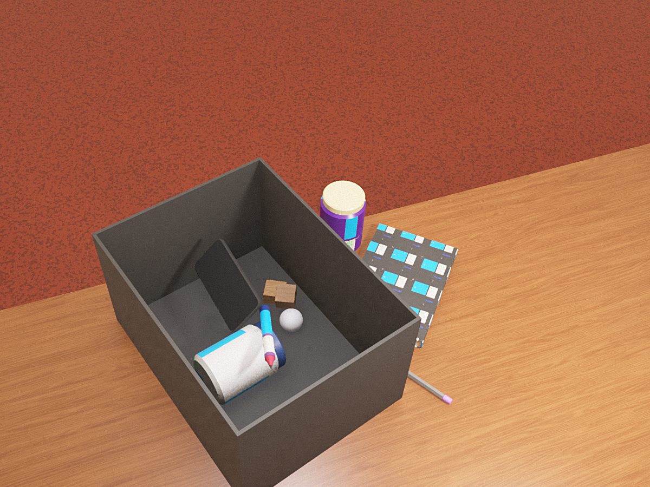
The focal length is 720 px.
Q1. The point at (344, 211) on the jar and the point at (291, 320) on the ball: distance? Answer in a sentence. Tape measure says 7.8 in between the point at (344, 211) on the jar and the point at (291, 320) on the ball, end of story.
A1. Going straight from the point at (344, 211) on the jar to the point at (291, 320) on the ball covers 7.8 in.

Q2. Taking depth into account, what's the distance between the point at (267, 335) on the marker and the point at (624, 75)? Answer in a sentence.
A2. The direct distance between the point at (267, 335) on the marker and the point at (624, 75) works out to 84.4 in.

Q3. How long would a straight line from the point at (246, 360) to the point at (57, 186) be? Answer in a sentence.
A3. The vector from the point at (246, 360) to the point at (57, 186) has a length of 53.3 in.

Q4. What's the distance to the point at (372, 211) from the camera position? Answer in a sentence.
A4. The camera sees the point at (372, 211) at a depth of 83.8 in.

